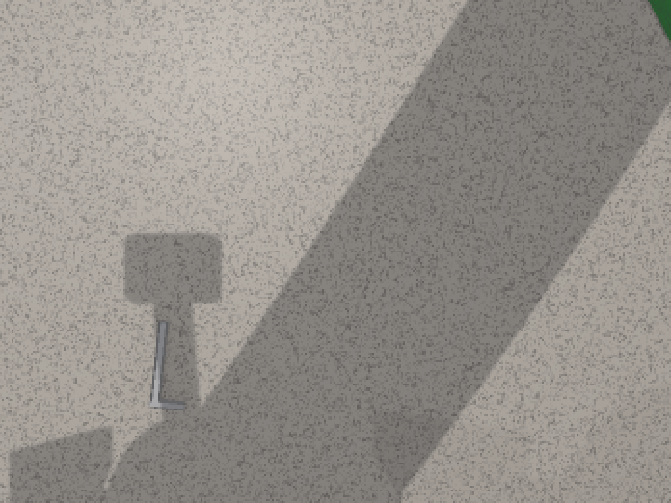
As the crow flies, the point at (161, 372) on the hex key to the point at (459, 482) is 153 mm.
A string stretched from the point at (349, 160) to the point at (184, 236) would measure 83 mm.
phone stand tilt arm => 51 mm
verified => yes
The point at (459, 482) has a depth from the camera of 433 mm.
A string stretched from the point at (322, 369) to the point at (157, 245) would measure 96 mm.
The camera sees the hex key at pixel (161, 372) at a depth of 402 mm.
